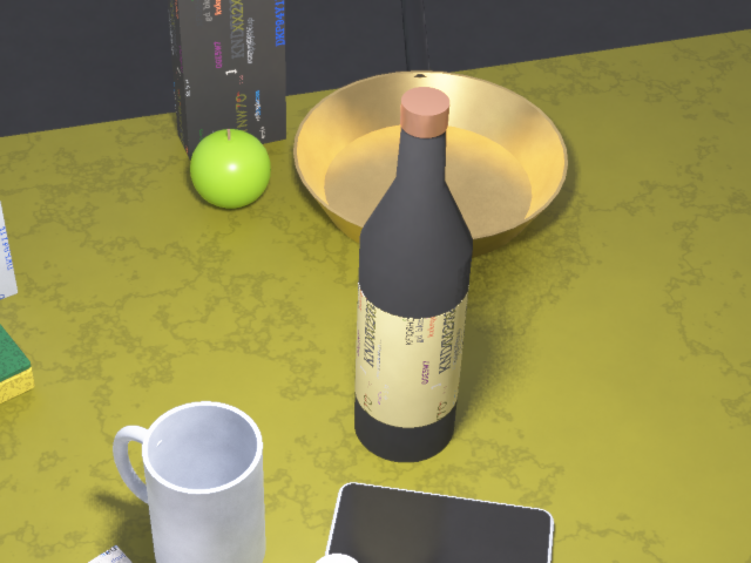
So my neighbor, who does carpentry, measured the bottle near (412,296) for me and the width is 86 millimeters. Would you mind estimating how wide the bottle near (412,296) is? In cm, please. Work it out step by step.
Physical size ≈ 8.6 cm, as given
There's nothing to calculate: the width is 8.6 cm.
